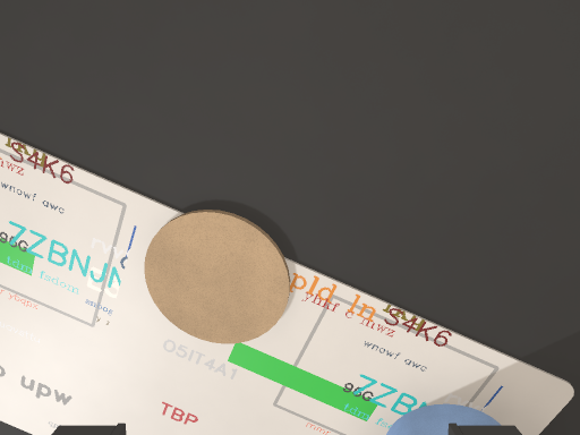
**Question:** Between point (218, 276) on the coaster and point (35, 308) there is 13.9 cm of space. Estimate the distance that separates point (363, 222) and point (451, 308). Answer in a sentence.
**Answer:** I get 7.4 cm.

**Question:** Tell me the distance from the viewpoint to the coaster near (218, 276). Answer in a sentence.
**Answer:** The depth is 27.4 cm.

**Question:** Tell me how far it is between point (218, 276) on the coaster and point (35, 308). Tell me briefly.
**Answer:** From what you told me, 13.9 cm.

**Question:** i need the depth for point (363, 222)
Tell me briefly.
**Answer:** Depth: 25.3 cm.

